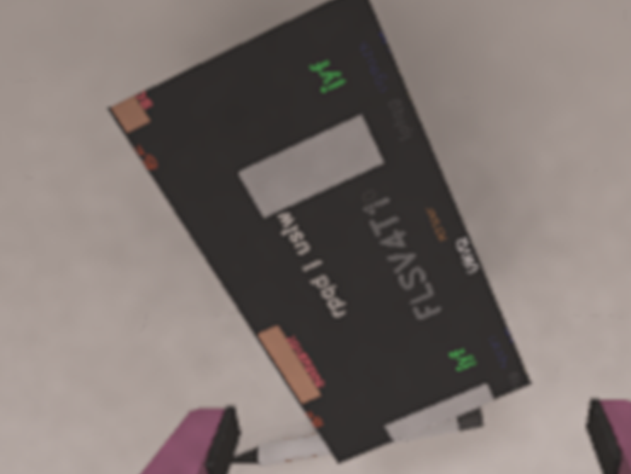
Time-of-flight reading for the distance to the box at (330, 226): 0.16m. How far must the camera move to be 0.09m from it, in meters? 0.07
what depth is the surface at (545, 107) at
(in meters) 0.21
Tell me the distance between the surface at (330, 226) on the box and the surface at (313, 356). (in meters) 0.04
